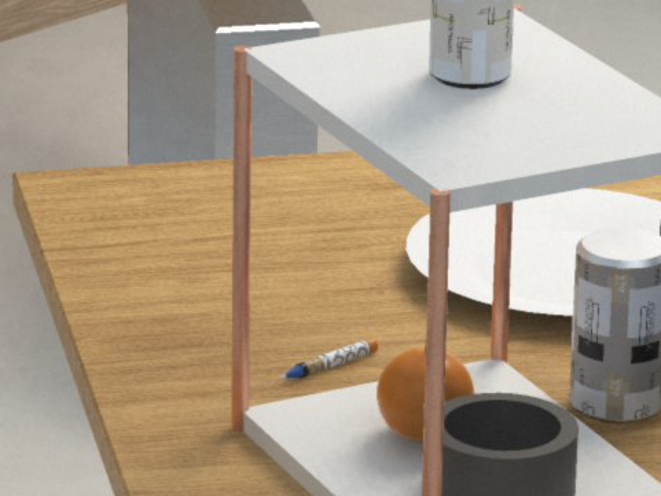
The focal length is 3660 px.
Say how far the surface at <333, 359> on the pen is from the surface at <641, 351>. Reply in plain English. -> 0.23 m or so.
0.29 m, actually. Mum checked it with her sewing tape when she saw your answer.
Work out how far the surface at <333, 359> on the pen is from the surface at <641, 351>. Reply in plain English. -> I get 0.29 m.
